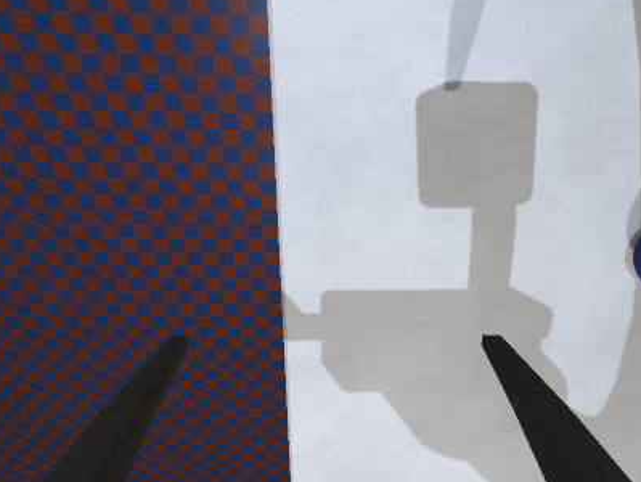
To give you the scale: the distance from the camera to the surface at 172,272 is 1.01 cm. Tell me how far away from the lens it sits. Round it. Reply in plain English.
Roughly 1.01 m. The 1.01 cm figure must have the wrong number or unit.

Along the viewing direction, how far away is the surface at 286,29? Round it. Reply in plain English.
Estimated at 0.14 m.

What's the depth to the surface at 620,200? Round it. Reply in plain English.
Depth: 0.17 m.

